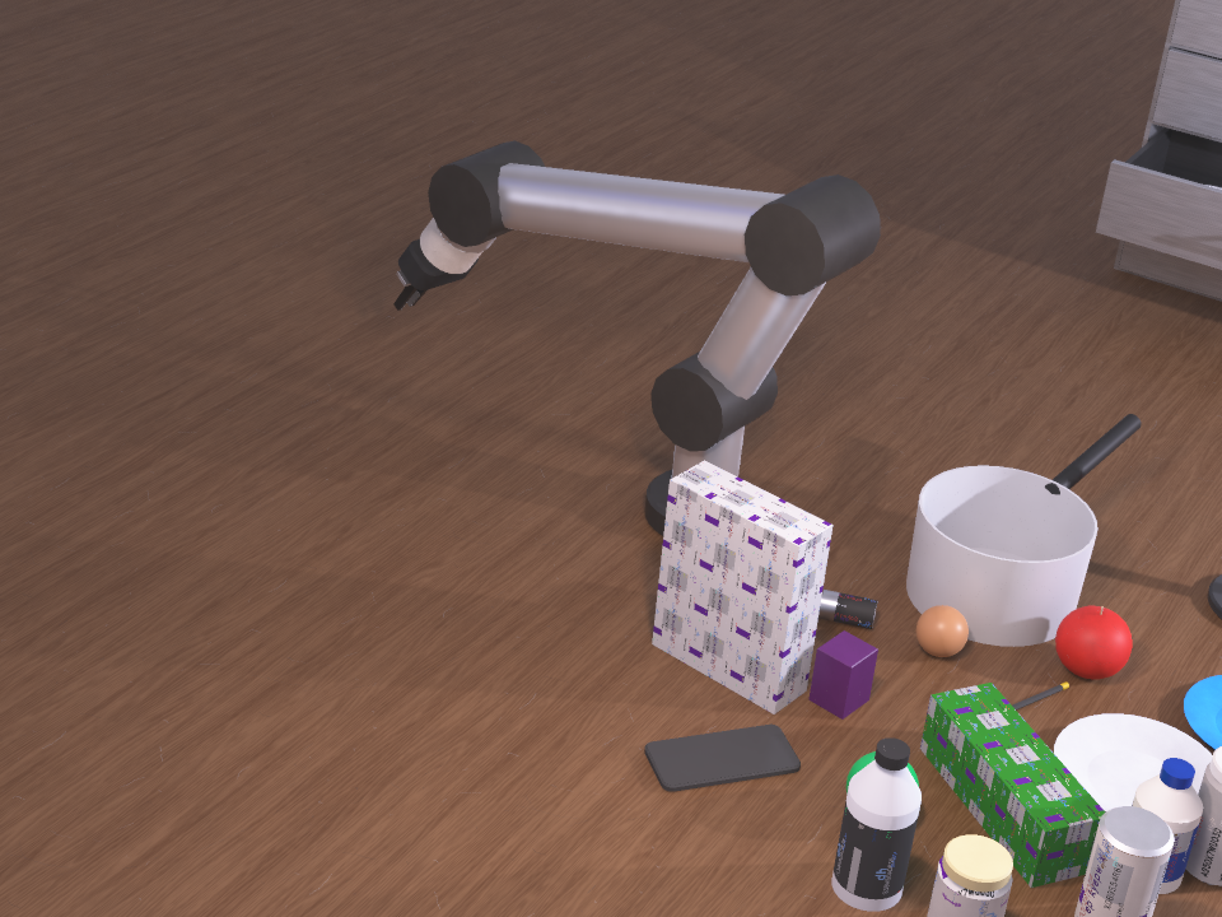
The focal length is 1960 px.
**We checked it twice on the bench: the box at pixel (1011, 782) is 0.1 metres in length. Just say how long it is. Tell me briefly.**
It's 0.1 metres.

